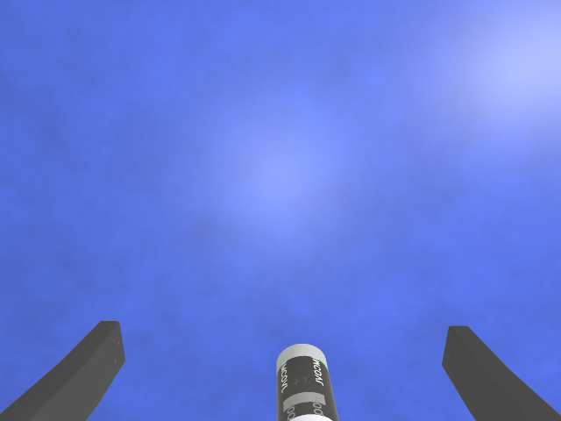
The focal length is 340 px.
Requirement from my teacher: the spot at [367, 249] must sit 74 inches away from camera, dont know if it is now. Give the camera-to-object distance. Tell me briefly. About 10.5 inches.
